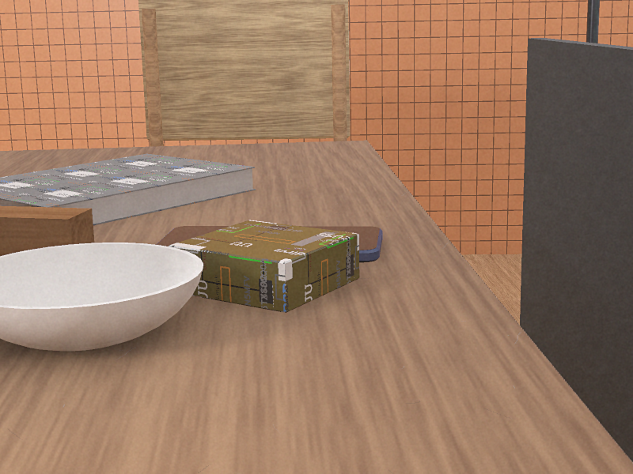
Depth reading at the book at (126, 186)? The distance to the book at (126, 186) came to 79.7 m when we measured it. About 79.7 cm, going by the photo. Is 79.7 m a typo?
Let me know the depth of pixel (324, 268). About 55.3 cm.
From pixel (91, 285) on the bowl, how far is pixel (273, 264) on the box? About 10.5 cm.
